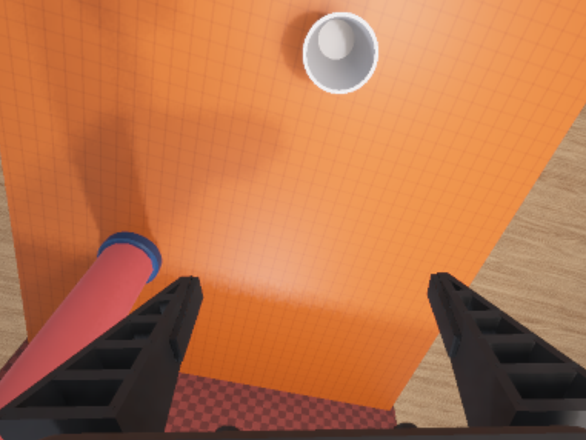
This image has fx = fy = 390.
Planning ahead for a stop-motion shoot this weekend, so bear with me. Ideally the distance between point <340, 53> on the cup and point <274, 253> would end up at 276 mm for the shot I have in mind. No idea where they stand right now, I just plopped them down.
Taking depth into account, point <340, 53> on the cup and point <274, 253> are 300 mm apart.
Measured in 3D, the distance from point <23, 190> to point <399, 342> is 635 mm.
